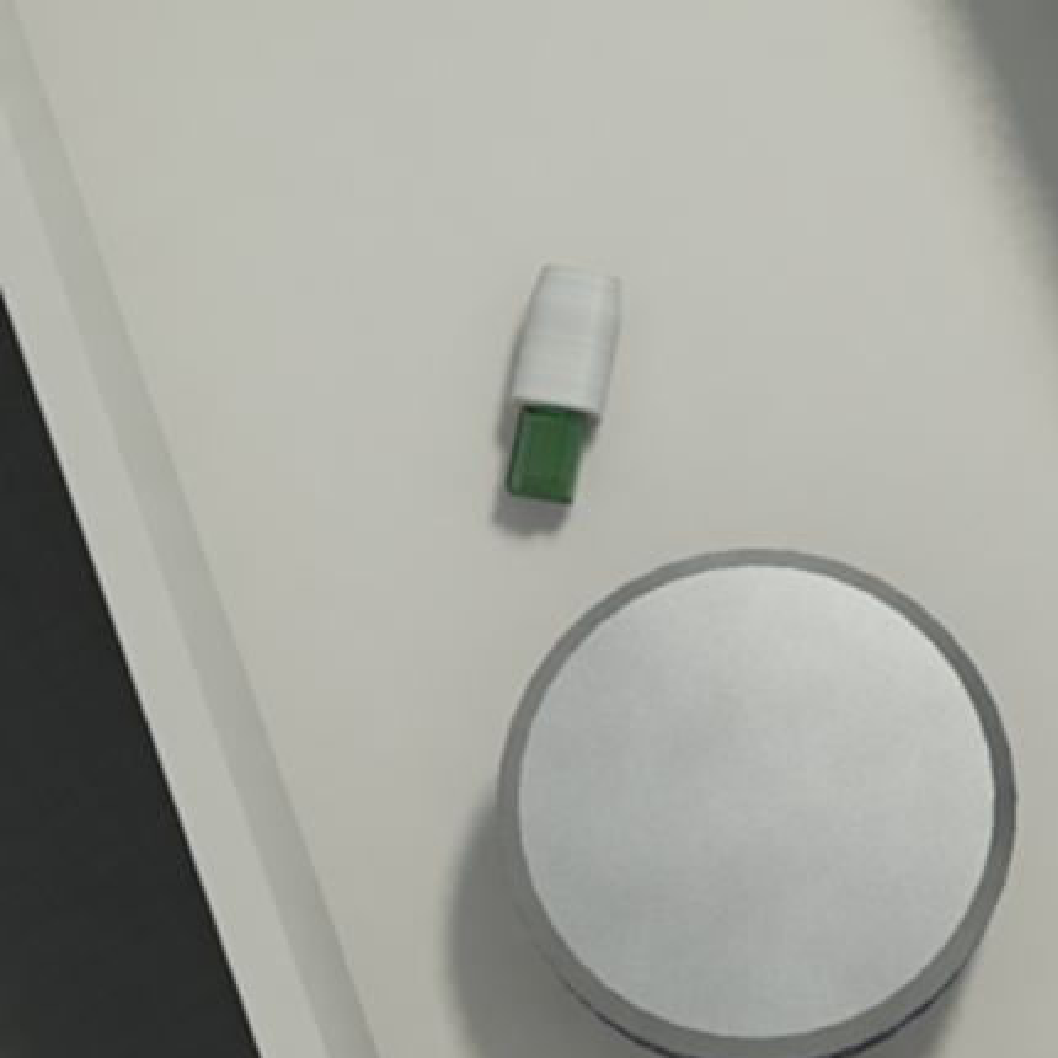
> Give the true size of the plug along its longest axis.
4.2 cm.
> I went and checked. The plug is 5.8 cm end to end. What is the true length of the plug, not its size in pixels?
5.8 cm.
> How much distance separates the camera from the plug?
77 cm.
